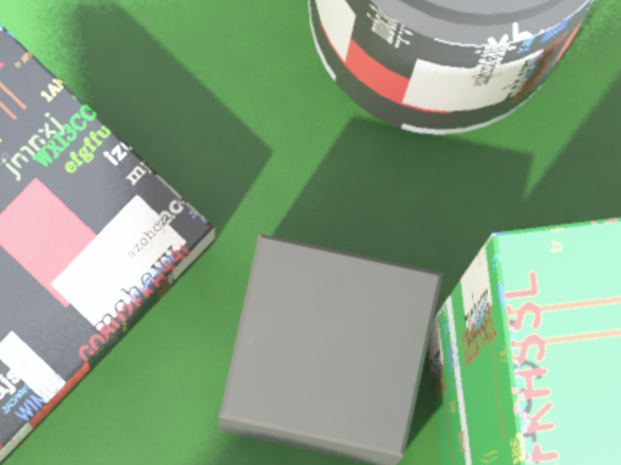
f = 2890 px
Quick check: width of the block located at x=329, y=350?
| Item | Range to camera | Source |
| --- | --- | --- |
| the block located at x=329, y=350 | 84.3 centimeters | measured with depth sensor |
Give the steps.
Distance from the camera = 84.3 cm (as stated)
Edge pixels: (239, 332), (421, 371)
Span in the image = √((421 − 239)² + (371 − 332)²) = 186 px
Physical span = distance from the camera × span in the image / focal length = 84.3 × 186 / 2890 = 5.4 cm
